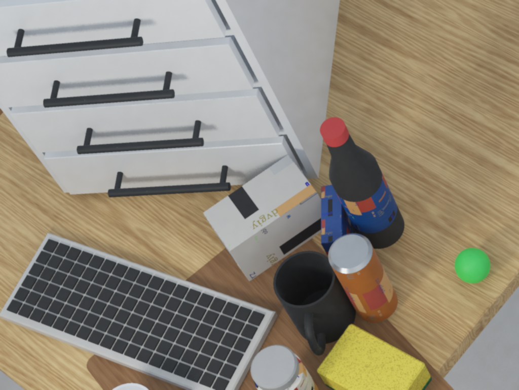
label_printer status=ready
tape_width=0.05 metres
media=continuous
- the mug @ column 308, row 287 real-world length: 0.12 metres
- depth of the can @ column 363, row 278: 2.04 metres
